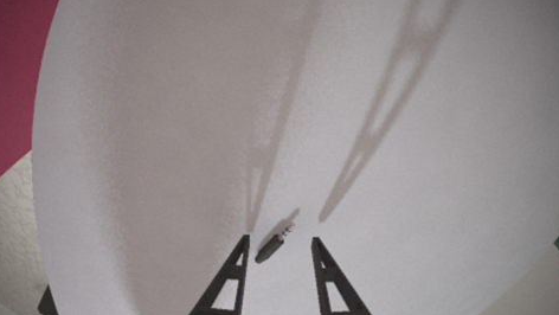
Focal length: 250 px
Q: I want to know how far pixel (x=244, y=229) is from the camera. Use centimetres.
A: 13.7 centimetres.
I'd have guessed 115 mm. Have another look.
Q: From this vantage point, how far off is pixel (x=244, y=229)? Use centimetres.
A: 13.7 centimetres.
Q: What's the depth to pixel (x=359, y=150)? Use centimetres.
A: 12 centimetres.
